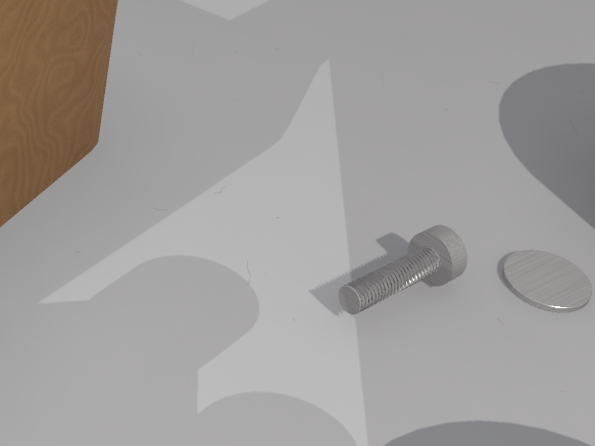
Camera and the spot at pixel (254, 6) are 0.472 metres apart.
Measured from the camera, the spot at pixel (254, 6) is 0.472 metres away.
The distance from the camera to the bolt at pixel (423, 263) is 0.35 metres.
